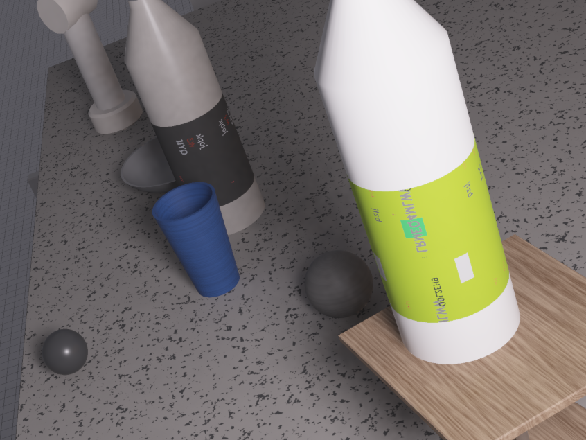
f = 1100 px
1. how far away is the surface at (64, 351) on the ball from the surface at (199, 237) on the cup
18.5 centimeters.
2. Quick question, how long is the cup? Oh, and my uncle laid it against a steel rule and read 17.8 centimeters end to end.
17.8 centimeters.
